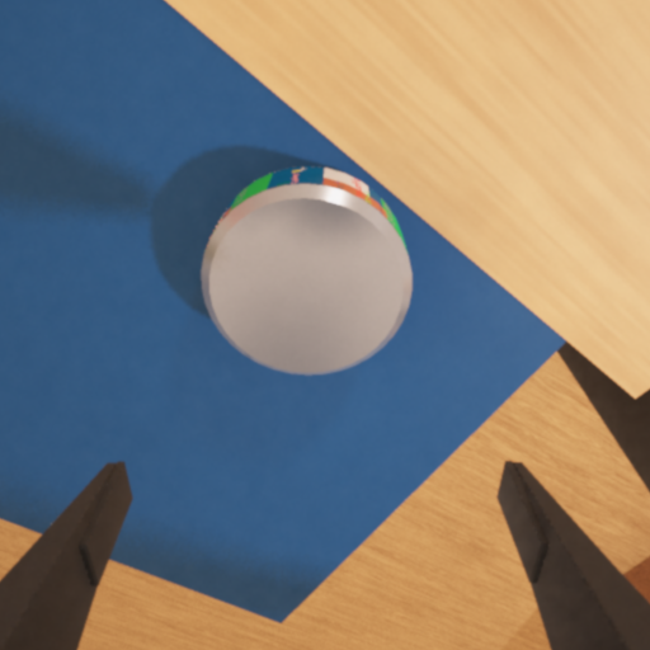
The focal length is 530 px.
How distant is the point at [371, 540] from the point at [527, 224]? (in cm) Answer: ~149 centimetres
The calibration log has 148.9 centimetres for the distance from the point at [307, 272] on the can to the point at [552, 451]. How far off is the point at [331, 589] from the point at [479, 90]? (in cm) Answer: ~191.2 centimetres
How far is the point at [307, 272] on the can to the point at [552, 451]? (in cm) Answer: 148.9 centimetres
